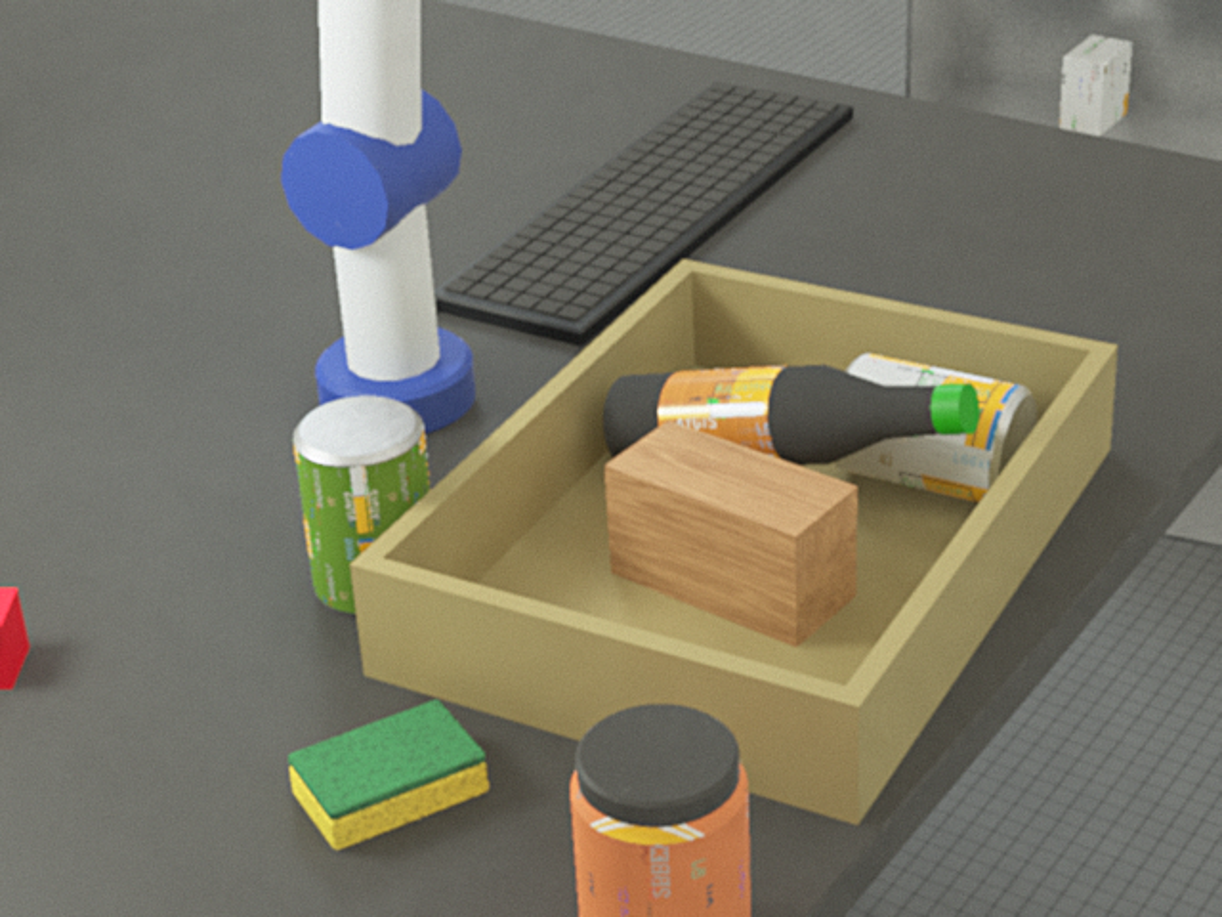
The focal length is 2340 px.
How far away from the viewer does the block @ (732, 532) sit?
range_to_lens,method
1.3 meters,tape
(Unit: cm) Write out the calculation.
Distance from the camera = 130.0 cm (as stated)
There's nothing to calculate: the depth is 130.0 cm.
